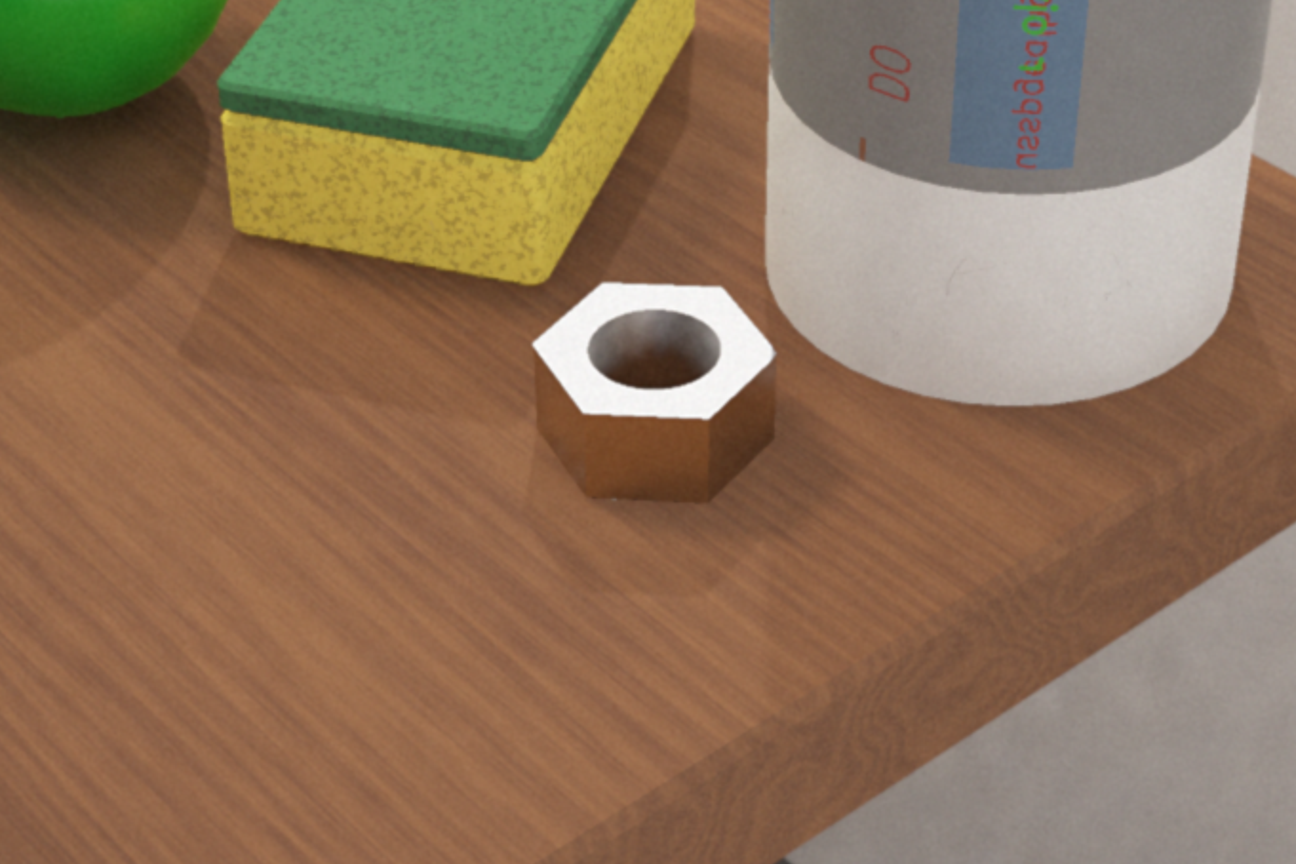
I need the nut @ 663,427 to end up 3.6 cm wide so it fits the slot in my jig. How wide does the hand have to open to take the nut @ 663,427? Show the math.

Distance ≈ 46.6 cm
Endpoints: (535, 389), (773, 398)
Apparent size = √((773 - 535)² + (398 - 389)²) = 238 px
Focal length ≈ 3060 px
Real size = distance × apparent size / focal length = 46.6 × 238 / 3060 = 3.6 cm
